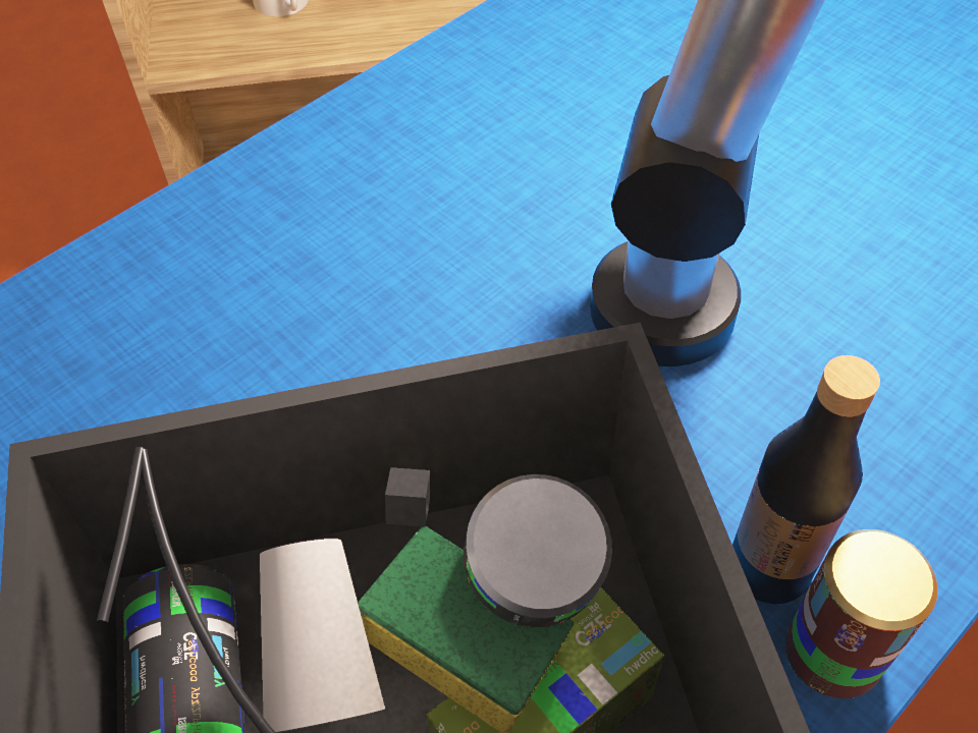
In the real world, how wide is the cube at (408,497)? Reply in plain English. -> 27 mm
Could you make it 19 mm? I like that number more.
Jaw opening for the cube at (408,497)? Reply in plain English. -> I'd estimate 27 mm.
